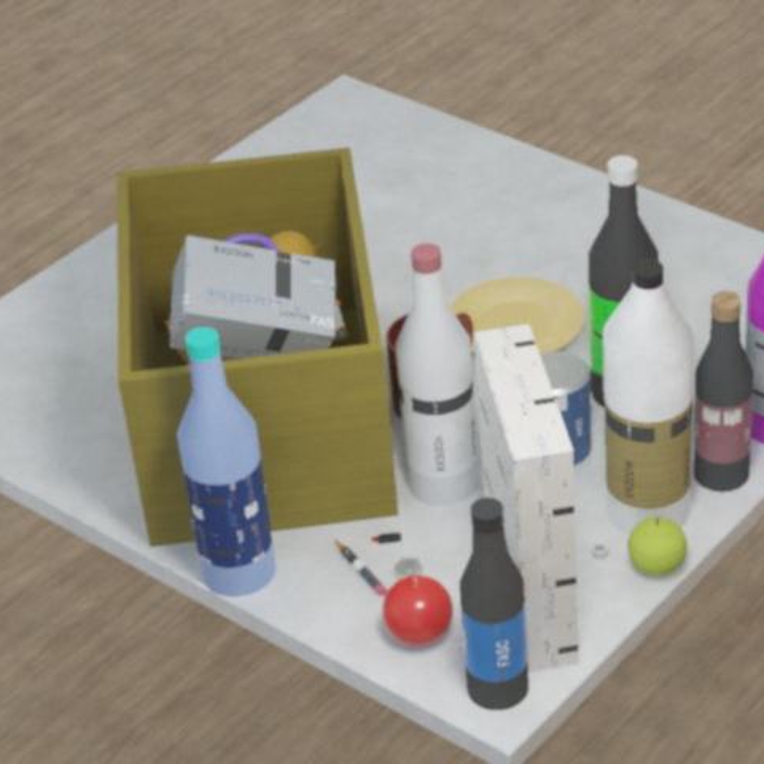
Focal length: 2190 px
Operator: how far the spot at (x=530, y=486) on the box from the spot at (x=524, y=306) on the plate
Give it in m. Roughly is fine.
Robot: 0.6 meters
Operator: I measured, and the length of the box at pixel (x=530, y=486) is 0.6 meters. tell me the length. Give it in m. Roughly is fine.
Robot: 0.6 meters
